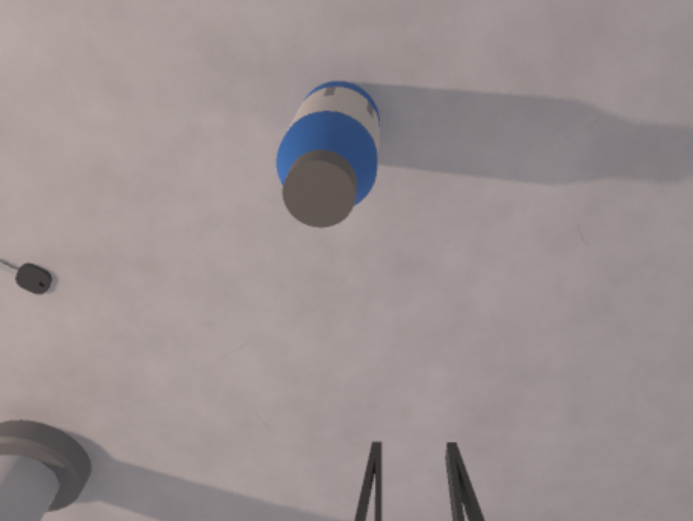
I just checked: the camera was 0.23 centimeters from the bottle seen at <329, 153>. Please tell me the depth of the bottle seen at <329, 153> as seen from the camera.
It looks closer to 22.4 centimeters, so I'd double-check that 0.23 centimeters.

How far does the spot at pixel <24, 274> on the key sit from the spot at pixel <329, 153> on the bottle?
They're about 26.6 centimeters apart.

